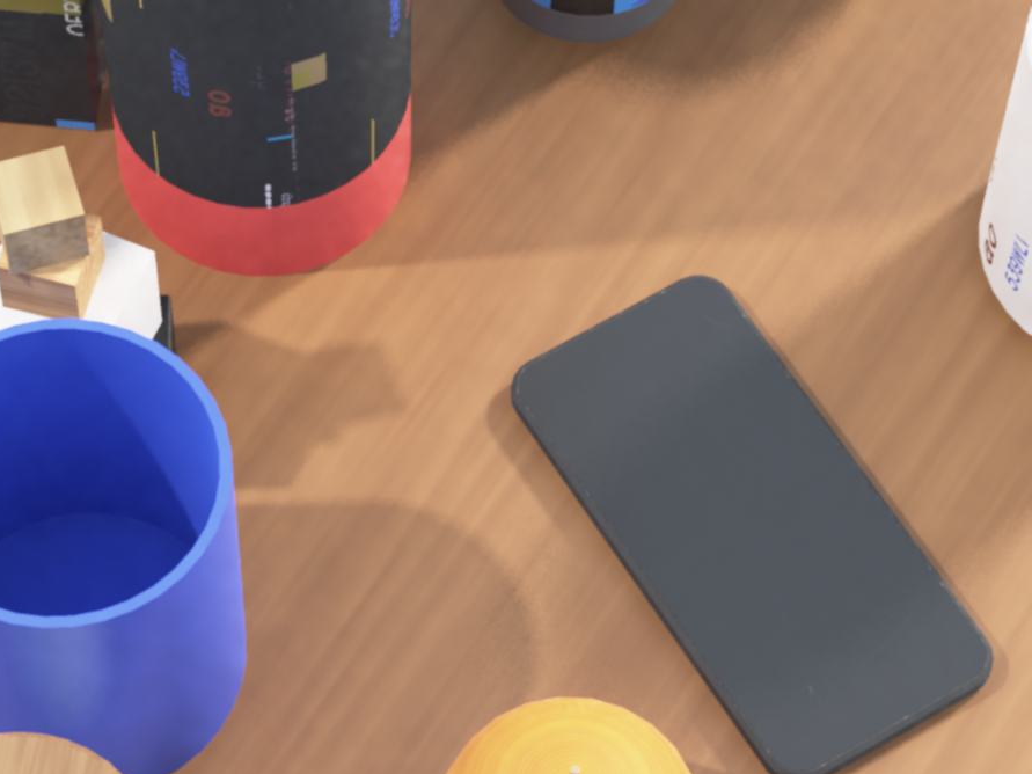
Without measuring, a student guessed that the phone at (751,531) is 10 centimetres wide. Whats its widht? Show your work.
Depth ≈ 118.5 cm
Endpoints: (647, 600), (852, 456)
Apparent span = √((852 - 647)² + (600 - 456)²) = 251 px
Focal length ≈ 4180 px
Real span = depth · apparent span / focal length = 118.5 · 251 / 4180 = 7.1 cm
